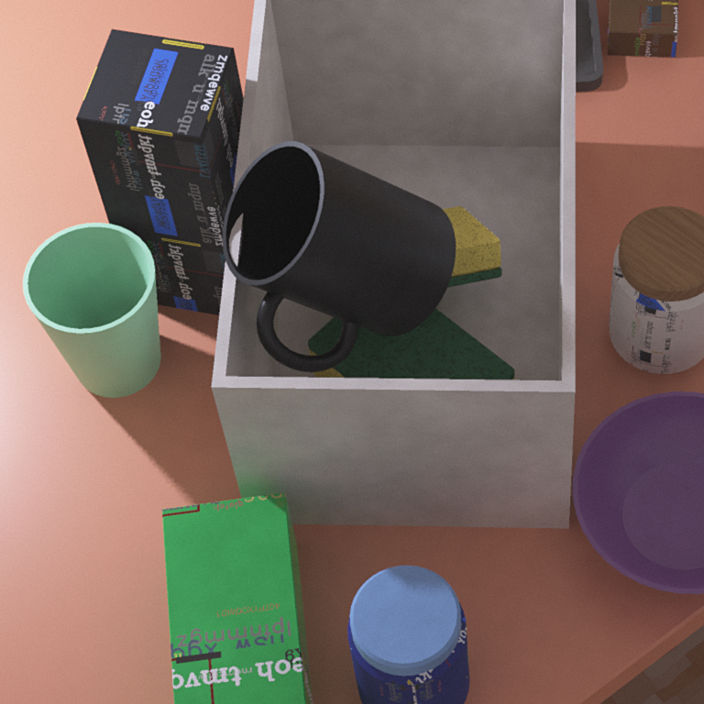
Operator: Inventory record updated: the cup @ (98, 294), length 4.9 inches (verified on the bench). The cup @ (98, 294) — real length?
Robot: 4.9 inches
